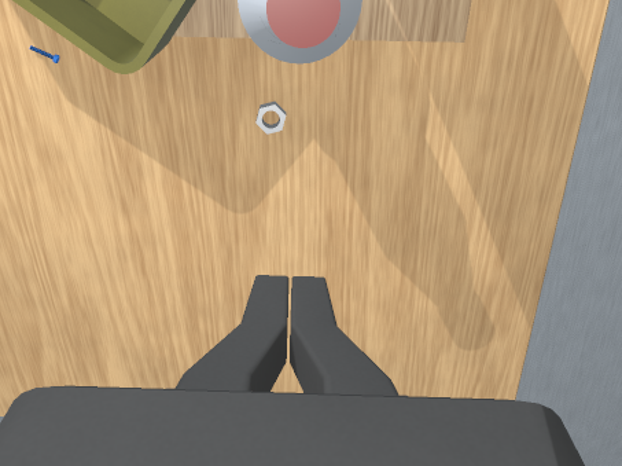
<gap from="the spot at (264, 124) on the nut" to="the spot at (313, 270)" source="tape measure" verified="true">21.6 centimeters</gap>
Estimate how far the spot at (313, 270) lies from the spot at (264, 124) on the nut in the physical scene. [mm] 216 millimeters.
